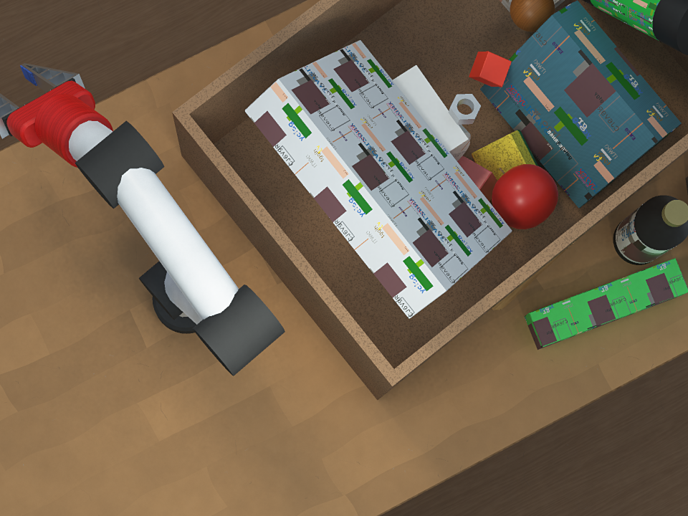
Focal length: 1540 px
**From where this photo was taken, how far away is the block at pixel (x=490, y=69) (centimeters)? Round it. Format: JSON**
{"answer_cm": 191}

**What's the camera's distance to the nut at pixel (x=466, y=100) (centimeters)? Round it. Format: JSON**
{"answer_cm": 184}

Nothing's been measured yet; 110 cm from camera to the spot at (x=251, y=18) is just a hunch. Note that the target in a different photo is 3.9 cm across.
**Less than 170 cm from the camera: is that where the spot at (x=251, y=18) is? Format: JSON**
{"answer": false}

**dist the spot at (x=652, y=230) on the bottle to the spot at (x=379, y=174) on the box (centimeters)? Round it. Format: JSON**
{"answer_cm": 37}

